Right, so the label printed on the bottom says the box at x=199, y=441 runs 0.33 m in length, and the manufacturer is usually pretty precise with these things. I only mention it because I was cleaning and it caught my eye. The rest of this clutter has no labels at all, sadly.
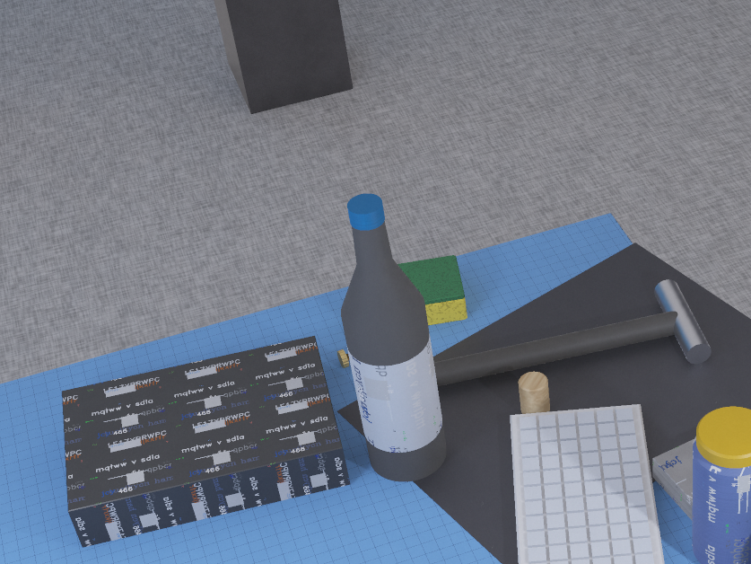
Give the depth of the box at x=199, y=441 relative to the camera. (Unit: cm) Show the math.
True size ≈ 33.0 cm (from the question)
Edges: (66, 470), (332, 408)
Size in the image = √((332 − 66)² + (470 − 408)²) = 273 px
Focal length ≈ 1530 px
Distance = focal length × true size / size in the image = 1530 × 33.0 / 273 = 184.9 cm
